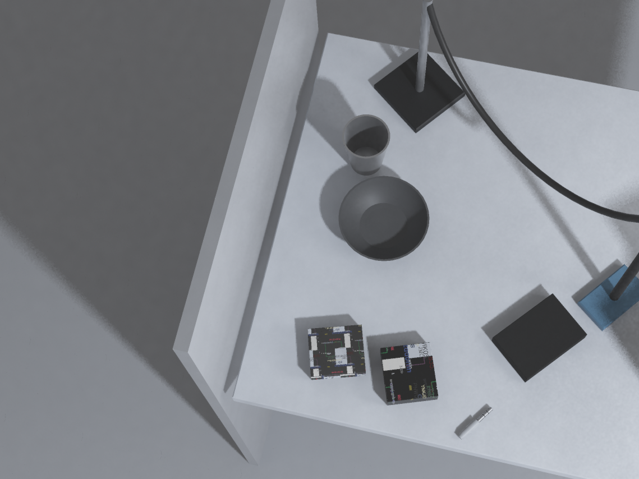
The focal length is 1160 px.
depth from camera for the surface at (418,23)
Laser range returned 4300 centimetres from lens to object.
That 4300 centimetres doesn't fit this picture. I'd estimate 274 centimetres.
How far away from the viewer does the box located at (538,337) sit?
174 centimetres
